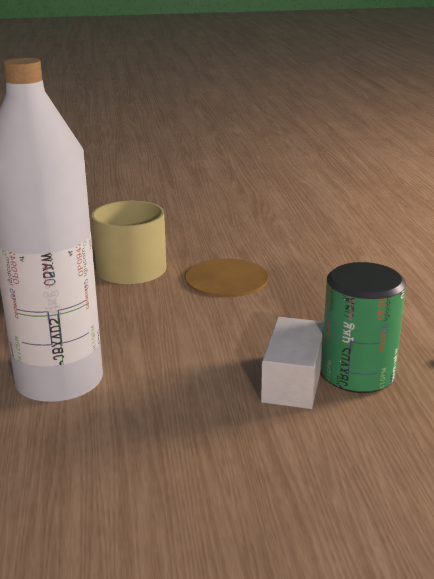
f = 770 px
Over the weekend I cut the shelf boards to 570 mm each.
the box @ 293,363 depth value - 711 mm
